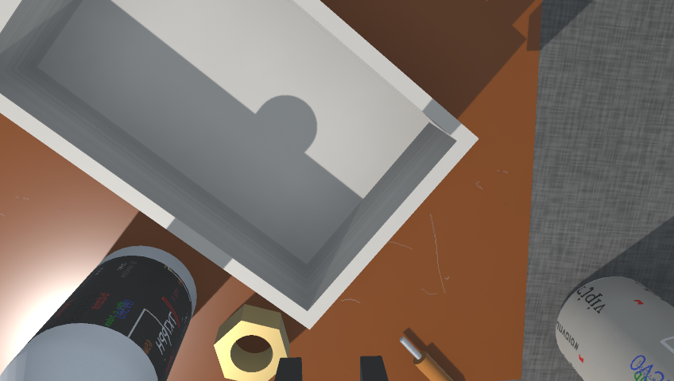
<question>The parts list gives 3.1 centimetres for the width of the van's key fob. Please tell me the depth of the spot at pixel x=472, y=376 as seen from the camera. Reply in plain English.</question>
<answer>It's 35.5 centimetres away.</answer>
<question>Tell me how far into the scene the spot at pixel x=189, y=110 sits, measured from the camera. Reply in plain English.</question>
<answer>Approximately 29.6 centimetres.</answer>
